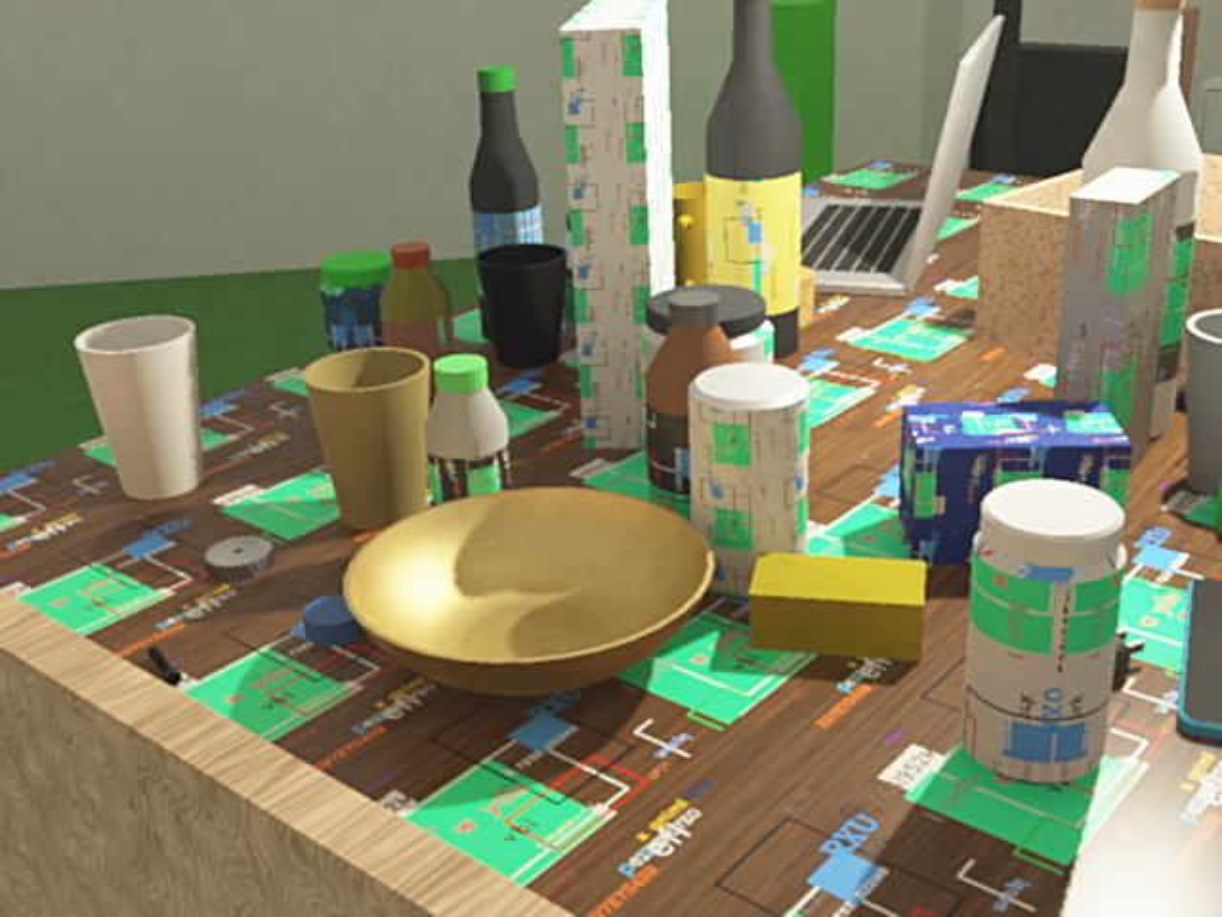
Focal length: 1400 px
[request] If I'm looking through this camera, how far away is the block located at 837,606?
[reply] 722 millimeters or so.
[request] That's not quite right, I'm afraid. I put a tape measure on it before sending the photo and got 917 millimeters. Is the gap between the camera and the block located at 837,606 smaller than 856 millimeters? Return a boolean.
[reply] false
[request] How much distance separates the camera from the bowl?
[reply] That's 1021 millimeters.
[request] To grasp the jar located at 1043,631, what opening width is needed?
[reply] 79 millimeters
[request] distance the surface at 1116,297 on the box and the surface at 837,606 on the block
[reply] I get 356 millimeters.
